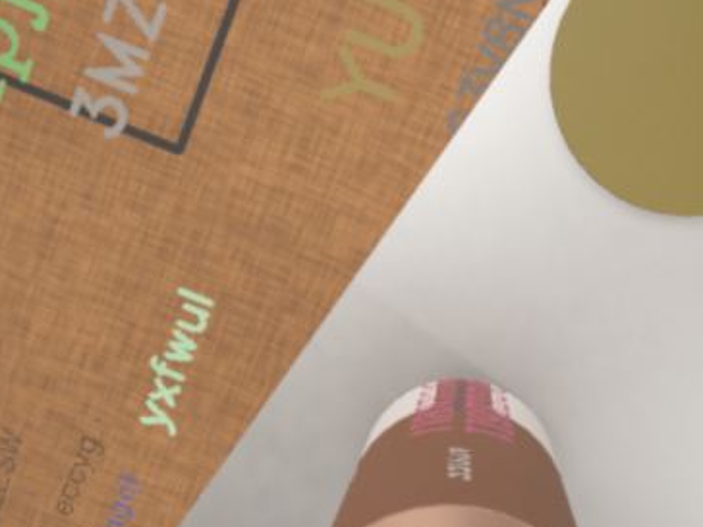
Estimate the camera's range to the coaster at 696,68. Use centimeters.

About 25.3cm.

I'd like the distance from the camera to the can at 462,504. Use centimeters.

The camera is 16.1cm from the can at 462,504.

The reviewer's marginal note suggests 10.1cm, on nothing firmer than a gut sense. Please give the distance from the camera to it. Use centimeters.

Looks like 16.1cm.

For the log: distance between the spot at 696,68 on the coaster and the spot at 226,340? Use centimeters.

roughly 18.1cm

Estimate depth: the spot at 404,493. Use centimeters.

Somewhere near 17.3cm.

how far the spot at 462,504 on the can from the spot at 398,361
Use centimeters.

They're about 11.9cm apart.

